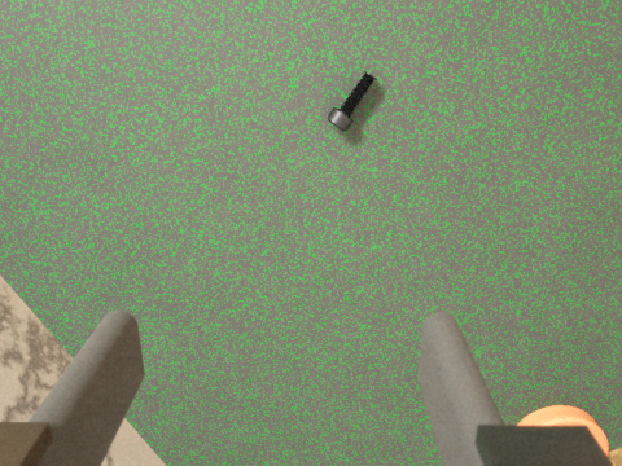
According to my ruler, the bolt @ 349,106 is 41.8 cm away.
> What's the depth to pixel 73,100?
43.3 cm.
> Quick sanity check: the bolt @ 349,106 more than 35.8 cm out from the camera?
Yes.
